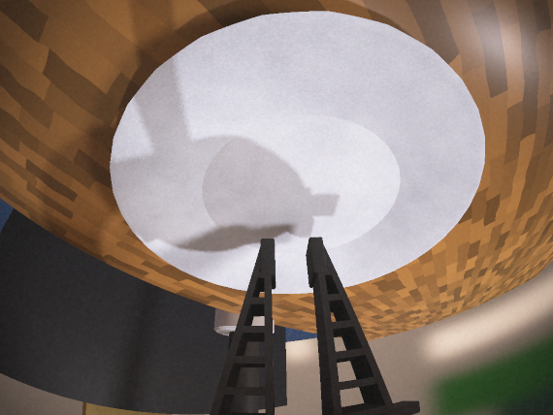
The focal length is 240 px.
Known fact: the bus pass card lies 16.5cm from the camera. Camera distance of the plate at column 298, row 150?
9.6cm or so.
